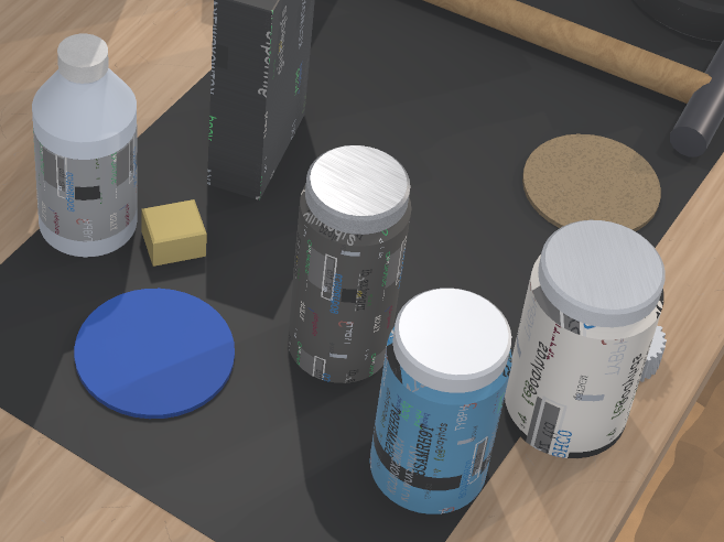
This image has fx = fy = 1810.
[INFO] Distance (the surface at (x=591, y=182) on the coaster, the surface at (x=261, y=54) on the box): 10.4 inches
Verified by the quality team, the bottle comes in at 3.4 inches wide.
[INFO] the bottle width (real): 3.4 inches
